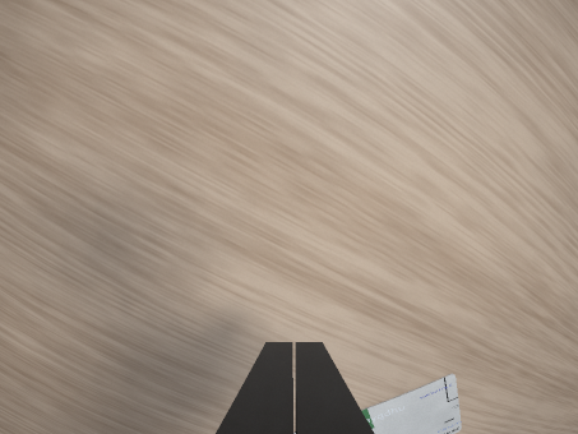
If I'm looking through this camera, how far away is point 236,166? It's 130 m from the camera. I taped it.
It looks closer to 130 mm, so I'd double-check that 130 m.
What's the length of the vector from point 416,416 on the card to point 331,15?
~189 mm.
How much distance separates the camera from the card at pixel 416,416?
~179 mm.
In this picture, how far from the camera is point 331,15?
~115 mm.
